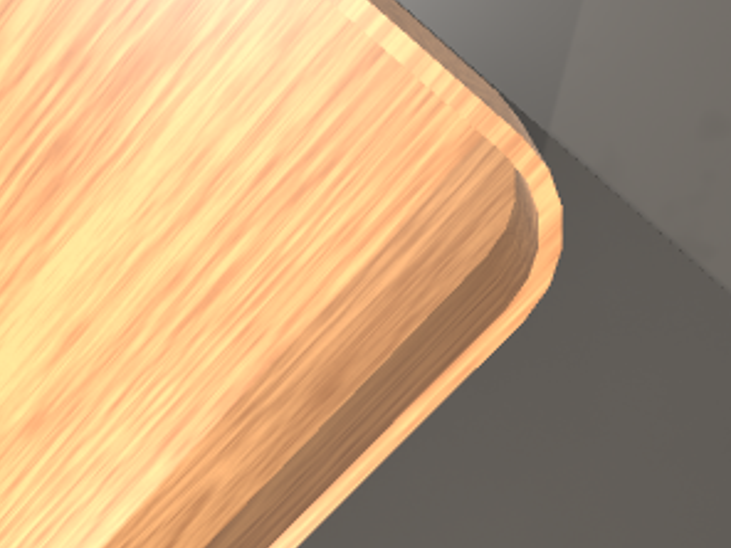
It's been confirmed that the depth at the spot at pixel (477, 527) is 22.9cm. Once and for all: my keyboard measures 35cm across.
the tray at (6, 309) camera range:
20.4cm.
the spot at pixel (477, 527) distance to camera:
22.9cm.
